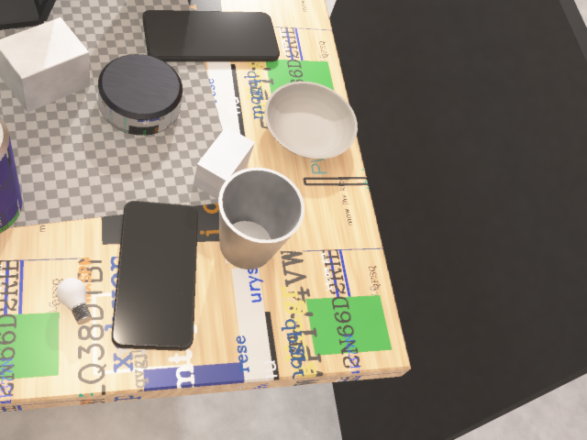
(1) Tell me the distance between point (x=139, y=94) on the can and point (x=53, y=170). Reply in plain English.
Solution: Estimated: 11.3 cm.
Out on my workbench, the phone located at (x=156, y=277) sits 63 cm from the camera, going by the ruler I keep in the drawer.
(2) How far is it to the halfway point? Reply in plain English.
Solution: That would be 31.5 cm.
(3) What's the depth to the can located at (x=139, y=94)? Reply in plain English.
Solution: That's 69.3 cm.
